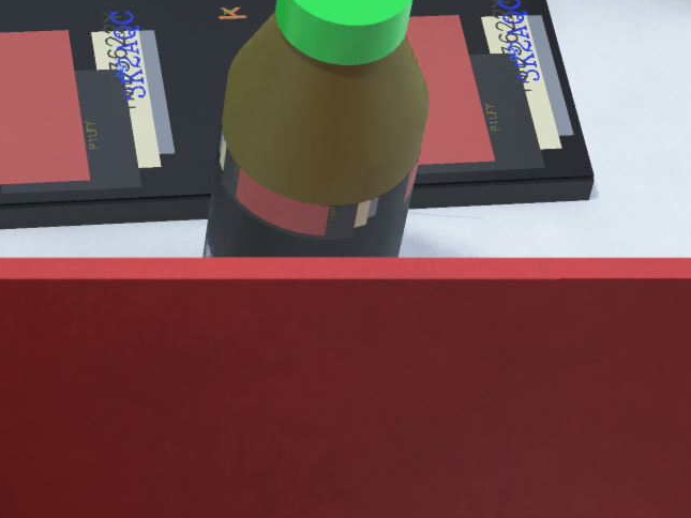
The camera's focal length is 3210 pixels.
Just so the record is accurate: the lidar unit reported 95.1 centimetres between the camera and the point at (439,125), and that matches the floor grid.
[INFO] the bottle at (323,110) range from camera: 80.9 centimetres
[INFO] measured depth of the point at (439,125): 95.1 centimetres
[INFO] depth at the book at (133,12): 96.5 centimetres
